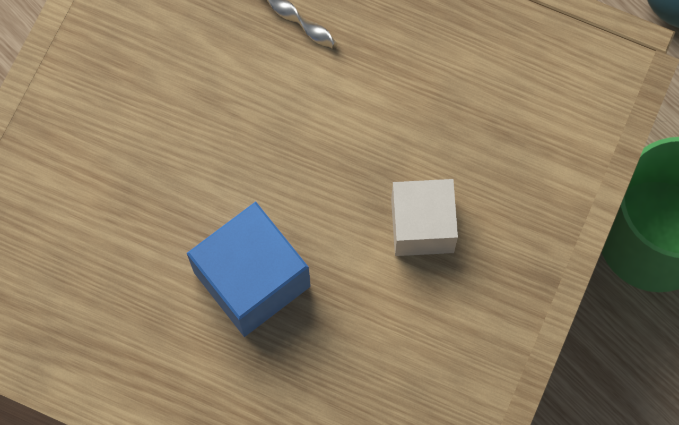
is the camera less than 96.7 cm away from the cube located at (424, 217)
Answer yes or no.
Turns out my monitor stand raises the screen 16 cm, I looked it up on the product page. yes
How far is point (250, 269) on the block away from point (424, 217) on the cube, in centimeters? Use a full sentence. The vector from point (250, 269) on the block to point (424, 217) on the cube has a length of 9.1 cm.
